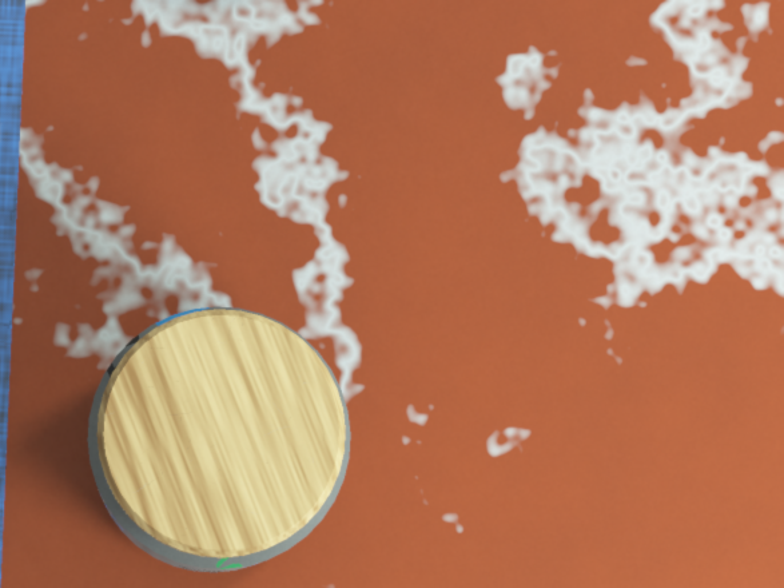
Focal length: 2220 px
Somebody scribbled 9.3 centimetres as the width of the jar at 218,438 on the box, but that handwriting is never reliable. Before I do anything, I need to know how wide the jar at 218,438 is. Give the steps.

Depth ≈ 66.1 cm
Edges: (88, 439), (349, 439)
Size in the image = 349 - 88 = 261 px
Actual size = depth · size in the image / focal length = 66.1 · 261 / 2220 = 7.8 cm
